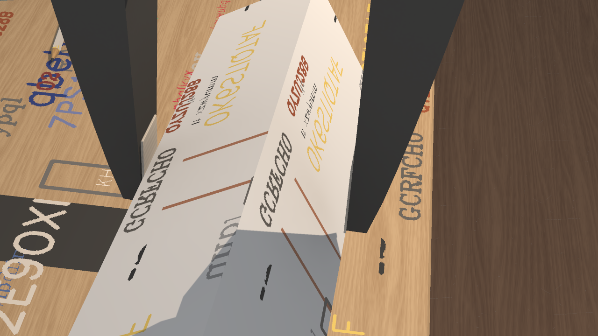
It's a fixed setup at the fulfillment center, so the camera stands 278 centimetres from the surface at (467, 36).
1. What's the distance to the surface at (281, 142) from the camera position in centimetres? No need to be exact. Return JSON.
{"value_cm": 34}
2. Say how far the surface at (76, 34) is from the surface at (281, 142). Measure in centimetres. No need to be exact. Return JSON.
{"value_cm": 8}
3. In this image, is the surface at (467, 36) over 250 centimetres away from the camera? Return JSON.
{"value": true}
